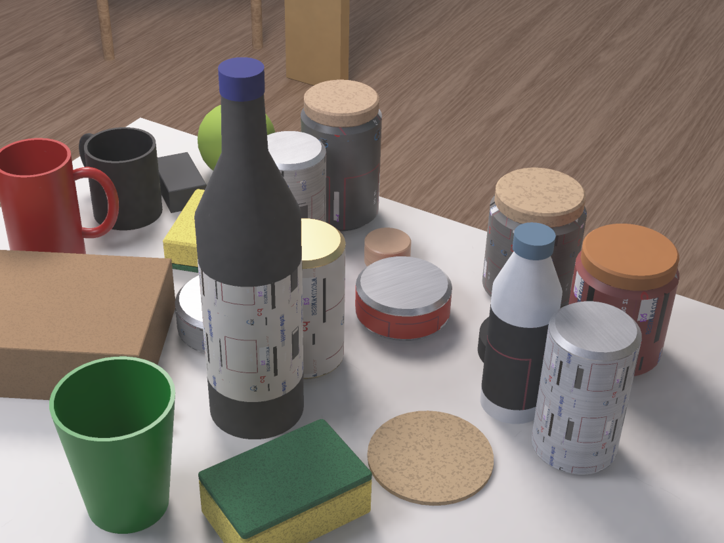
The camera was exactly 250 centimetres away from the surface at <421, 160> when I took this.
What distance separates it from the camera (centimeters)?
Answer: I'll go with the given 250 centimetres.
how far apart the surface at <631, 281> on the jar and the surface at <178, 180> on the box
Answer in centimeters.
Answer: It comes to 47.9 centimetres.
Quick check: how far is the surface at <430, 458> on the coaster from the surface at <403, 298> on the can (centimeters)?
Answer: I get 16.4 centimetres.
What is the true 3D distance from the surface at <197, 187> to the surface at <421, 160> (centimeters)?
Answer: It comes to 140.6 centimetres.
